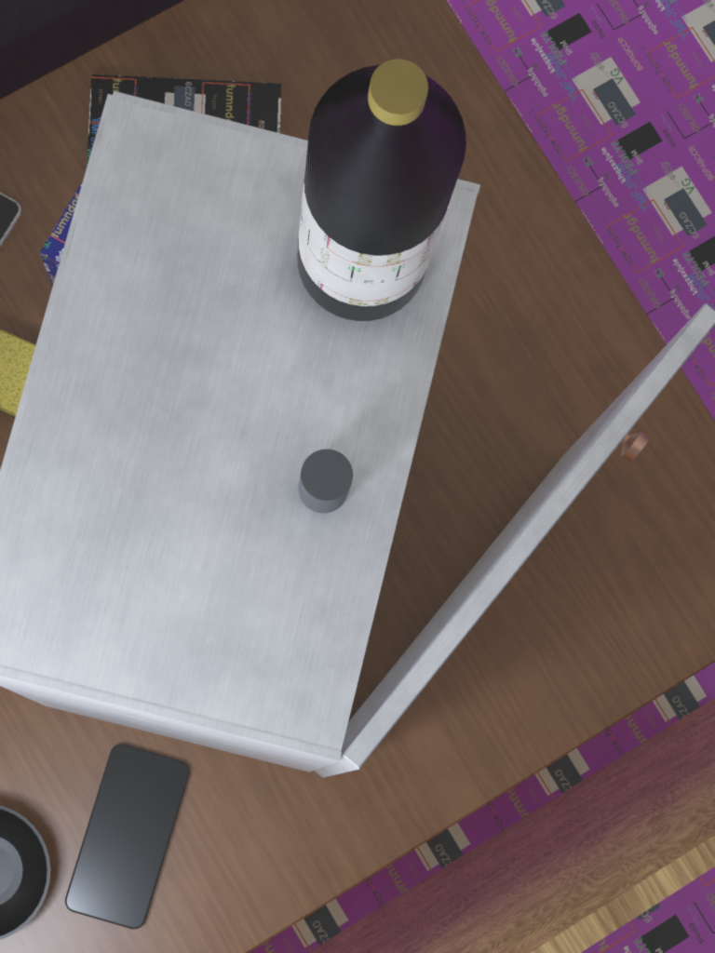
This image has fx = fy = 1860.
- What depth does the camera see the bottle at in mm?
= 1013
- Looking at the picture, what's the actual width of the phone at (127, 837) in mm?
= 78
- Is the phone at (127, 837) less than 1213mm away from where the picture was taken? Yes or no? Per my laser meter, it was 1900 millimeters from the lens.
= no
